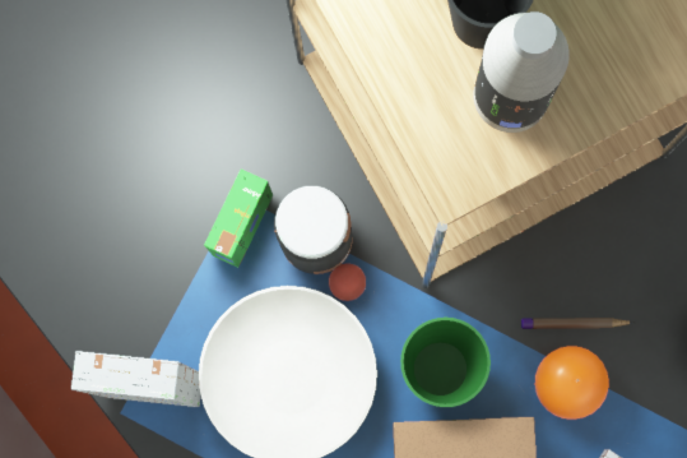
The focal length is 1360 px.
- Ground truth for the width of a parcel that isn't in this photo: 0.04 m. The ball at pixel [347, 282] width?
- 0.04 m
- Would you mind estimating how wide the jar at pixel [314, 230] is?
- 0.08 m
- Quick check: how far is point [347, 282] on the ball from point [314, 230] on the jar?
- 0.09 m
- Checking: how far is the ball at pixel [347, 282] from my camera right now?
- 1.43 m
